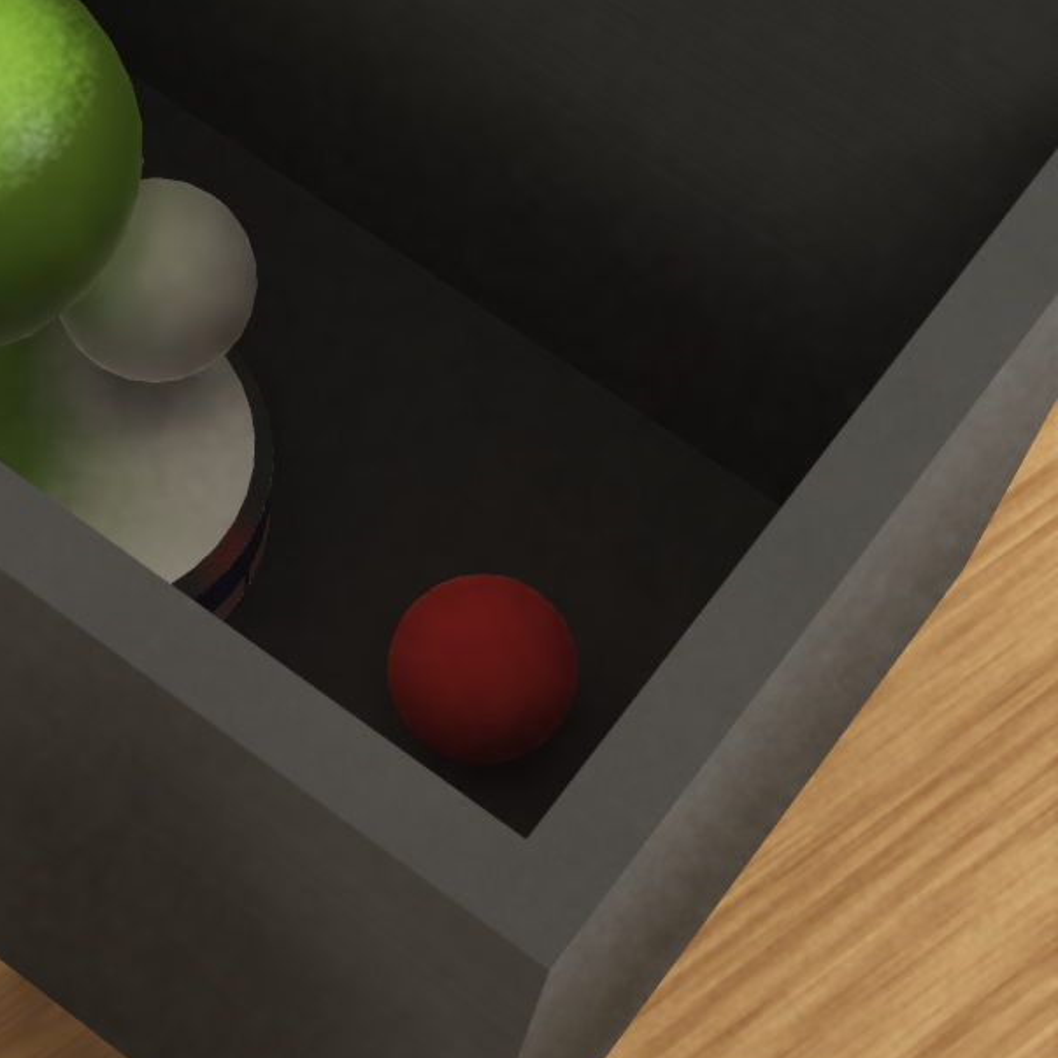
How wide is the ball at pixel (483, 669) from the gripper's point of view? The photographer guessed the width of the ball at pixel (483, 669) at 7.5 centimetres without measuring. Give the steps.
Distance ~ 66.0 cm
Edges: (399, 627), (567, 711)
Size in pixels = sqrt((567 - 399)**2 + (711 - 627)**2) = 188 px
Focal length ~ 3190 px
Actual size = distance * size in pixels / focal length = 66.0 * 188 / 3190 = 3.9 cm
